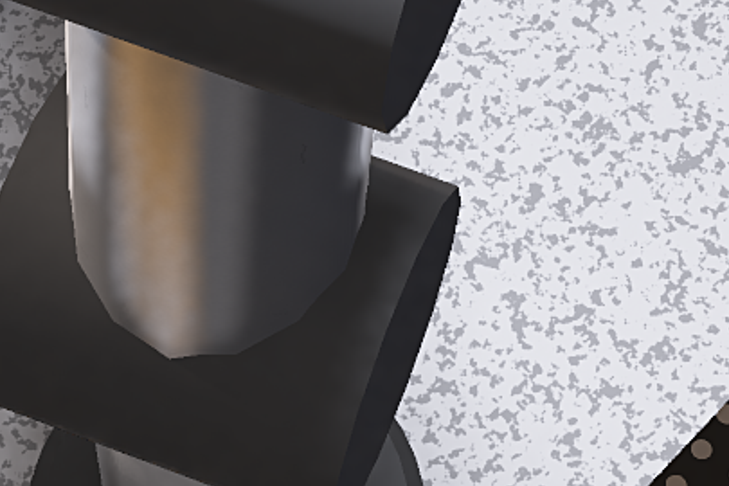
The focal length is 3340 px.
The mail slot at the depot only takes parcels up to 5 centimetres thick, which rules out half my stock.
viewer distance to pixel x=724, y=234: 79.2 centimetres
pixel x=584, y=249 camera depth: 79 centimetres
